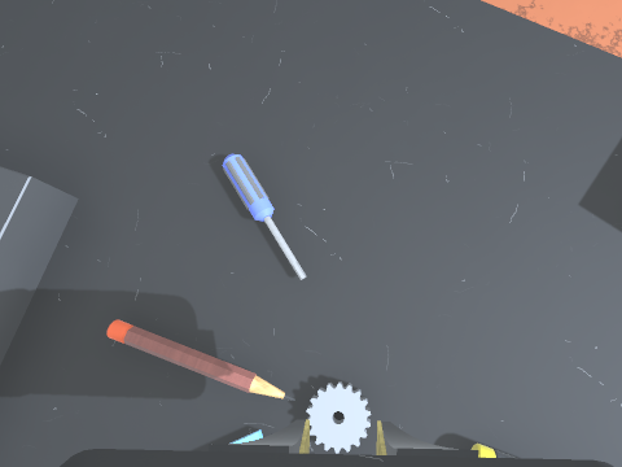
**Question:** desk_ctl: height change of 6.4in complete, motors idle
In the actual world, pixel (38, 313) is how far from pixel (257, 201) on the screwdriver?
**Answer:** 5.7in.

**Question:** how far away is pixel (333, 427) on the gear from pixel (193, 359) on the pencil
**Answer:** 3.3in.

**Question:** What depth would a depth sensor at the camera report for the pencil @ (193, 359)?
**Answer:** 9.4in.

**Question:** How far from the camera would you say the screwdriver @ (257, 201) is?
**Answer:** 9.9in.

